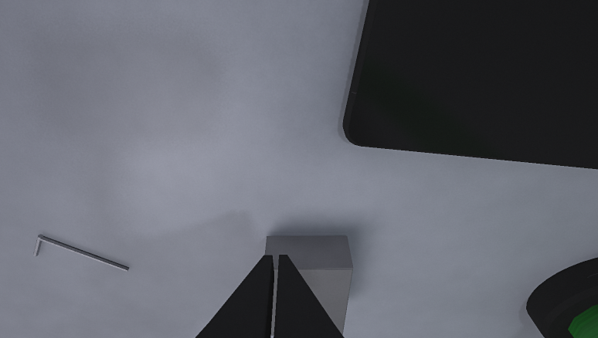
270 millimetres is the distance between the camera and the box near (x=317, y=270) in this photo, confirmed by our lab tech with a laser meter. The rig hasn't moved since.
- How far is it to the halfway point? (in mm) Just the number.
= 135
